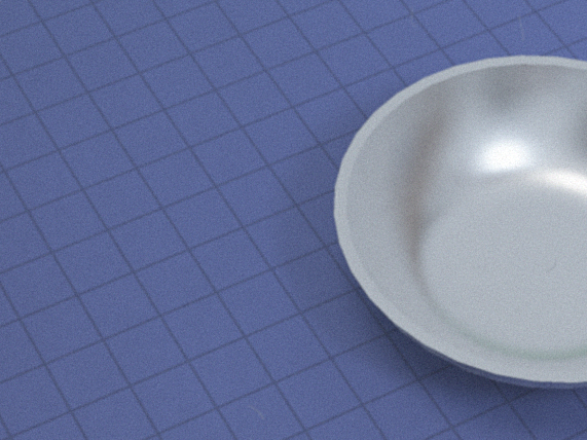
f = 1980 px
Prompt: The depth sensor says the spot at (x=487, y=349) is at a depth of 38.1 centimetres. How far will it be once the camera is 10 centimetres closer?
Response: 28.1 centimetres.

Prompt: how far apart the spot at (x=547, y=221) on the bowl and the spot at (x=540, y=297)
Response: 2 centimetres.

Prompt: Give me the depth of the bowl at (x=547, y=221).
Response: 40.3 centimetres.

